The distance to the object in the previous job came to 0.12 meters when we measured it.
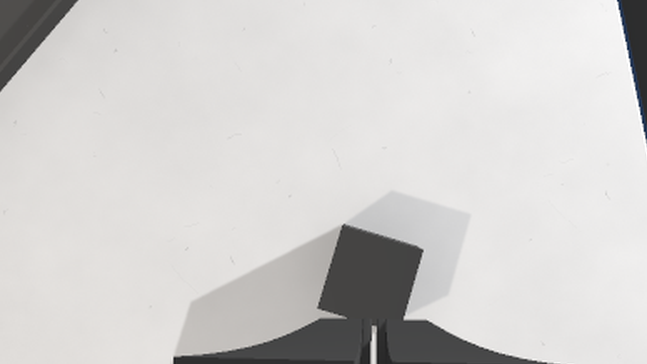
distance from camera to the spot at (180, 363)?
It's roughly 0.082 meters from the lens.
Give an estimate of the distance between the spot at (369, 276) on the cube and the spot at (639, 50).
Approximately 0.987 meters.
